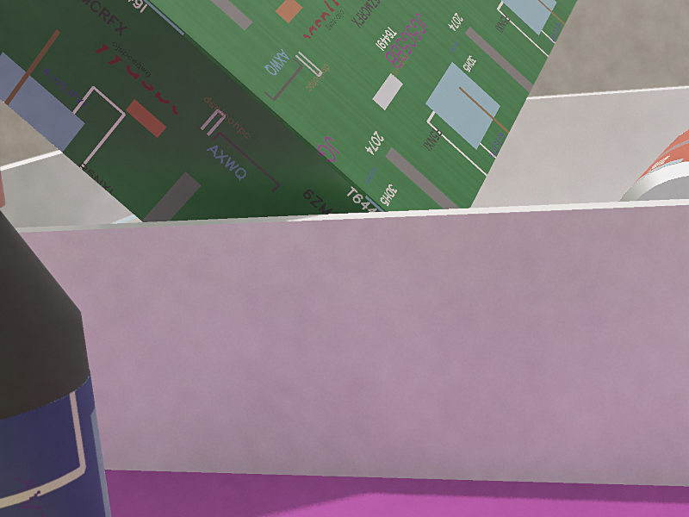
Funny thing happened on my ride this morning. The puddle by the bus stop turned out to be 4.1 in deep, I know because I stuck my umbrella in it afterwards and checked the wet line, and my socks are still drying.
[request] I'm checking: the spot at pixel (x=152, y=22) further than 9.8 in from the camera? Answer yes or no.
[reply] Yes.
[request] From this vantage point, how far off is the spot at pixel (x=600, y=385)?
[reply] 14.7 in.
